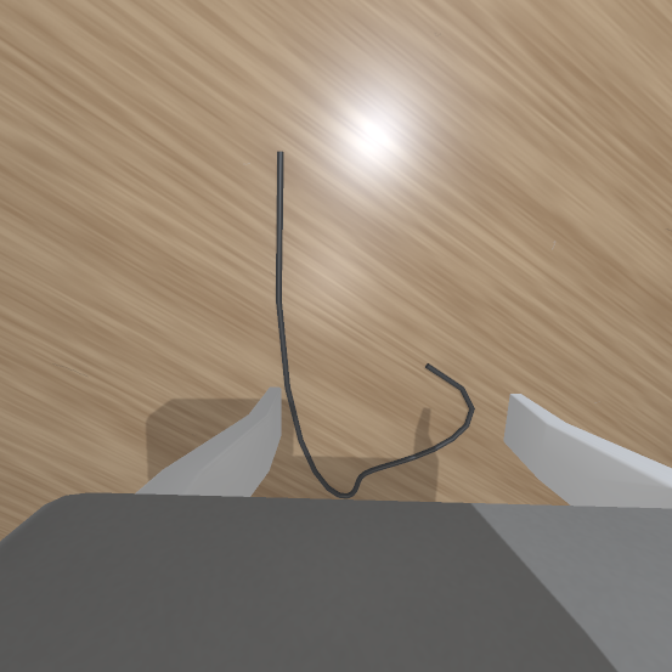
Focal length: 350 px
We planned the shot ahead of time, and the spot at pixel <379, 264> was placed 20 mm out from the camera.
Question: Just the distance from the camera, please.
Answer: That 20 mm doesn't fit this picture. I'd estimate 20.2 cm.

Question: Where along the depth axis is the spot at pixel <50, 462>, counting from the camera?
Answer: roughly 22.3 cm

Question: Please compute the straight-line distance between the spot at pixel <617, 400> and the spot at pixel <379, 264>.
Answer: roughly 18.4 cm

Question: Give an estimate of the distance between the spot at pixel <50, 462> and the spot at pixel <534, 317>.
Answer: roughly 31.8 cm

